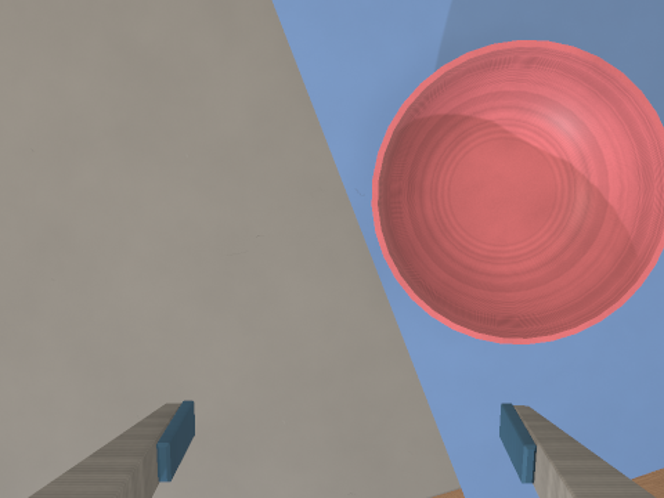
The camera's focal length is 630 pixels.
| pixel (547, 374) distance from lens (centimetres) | 36.2 |
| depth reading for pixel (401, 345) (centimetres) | 36.6 |
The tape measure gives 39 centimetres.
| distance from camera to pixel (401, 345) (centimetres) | 39 |
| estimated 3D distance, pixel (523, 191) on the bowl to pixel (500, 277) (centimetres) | 5.3 |
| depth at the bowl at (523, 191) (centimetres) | 36.7 |
